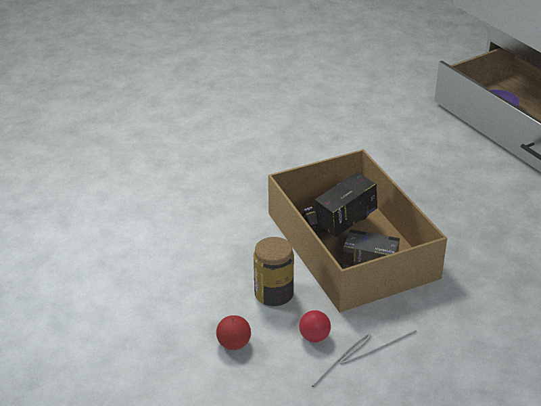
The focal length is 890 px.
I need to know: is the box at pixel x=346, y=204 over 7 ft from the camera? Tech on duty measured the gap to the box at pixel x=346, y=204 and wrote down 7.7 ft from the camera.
yes
